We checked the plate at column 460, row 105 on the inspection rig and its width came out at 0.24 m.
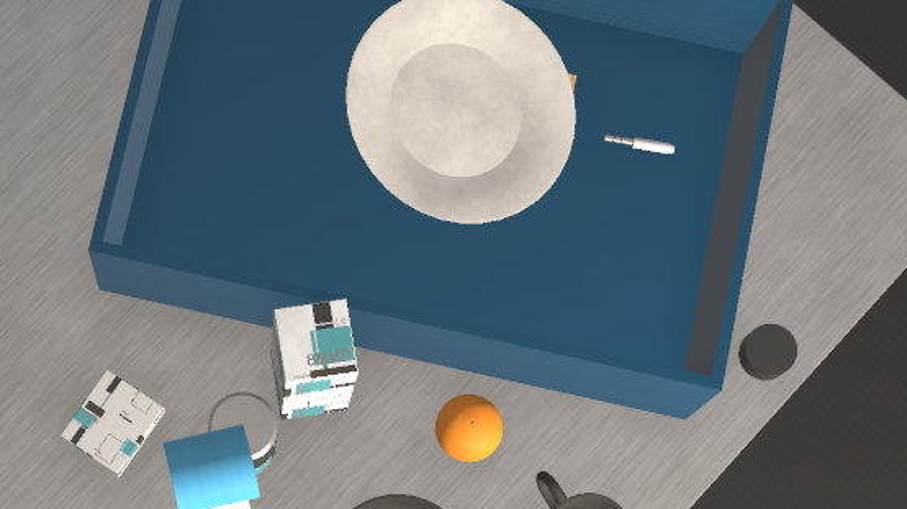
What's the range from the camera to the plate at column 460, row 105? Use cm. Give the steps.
True span = 24.0 cm (as stated)
Edges: (375, 20), (545, 190)
Span in pixels = √((545 − 375)² + (190 − 20)²) = 240 px
Focal length ≈ 2210 px
Distance from the camera = focal length × true span ÷ span in pixels = 2210 × 24.0 ÷ 240 = 221.0 cm
